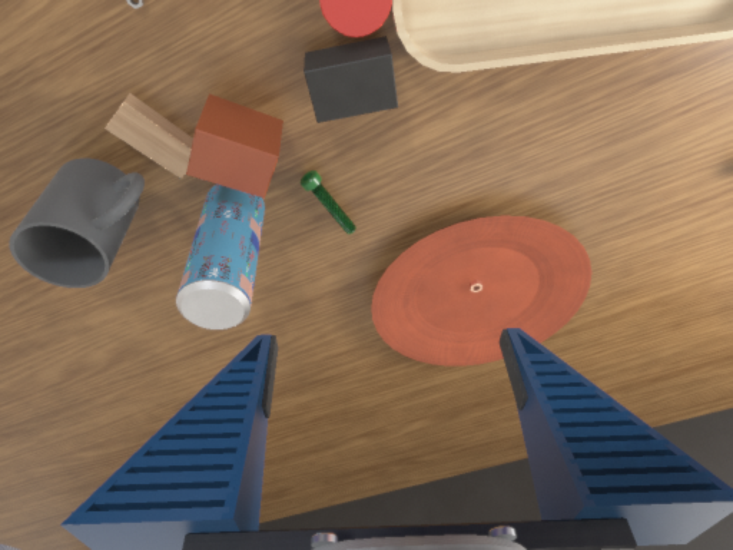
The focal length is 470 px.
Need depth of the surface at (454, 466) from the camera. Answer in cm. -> 89.2
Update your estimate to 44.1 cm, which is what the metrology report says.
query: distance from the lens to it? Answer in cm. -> 44.1
